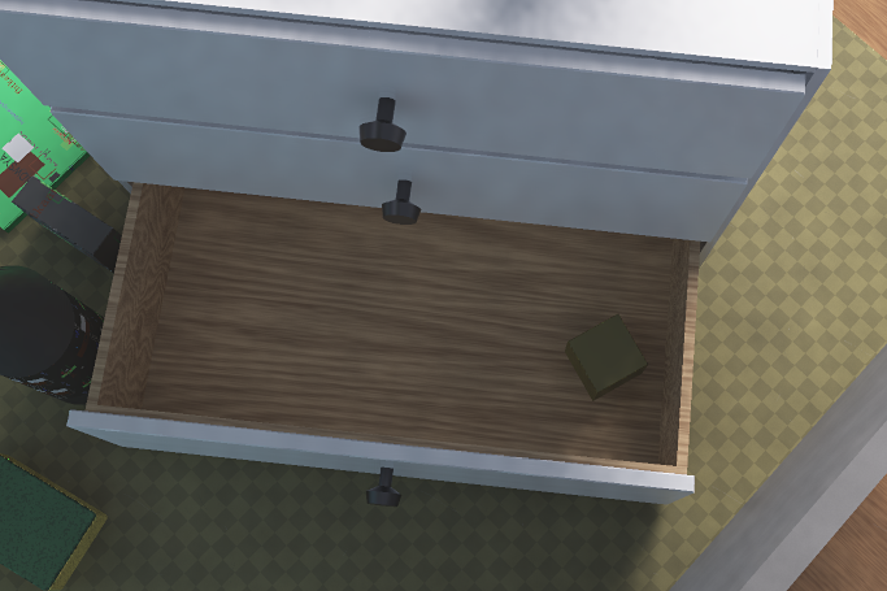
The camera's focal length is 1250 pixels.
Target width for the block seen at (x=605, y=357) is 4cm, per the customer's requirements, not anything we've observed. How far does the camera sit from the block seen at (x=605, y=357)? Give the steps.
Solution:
Real span ≈ 5.5 cm
Endpoints: (577, 373), (634, 340)
Span in the image = sqrt((634 - 577)^2 + (373 - 340)^2) = 66 px
Depth = focal length * real span / span in the image = 1250 * 5.5 / 66 = 104.2 cm
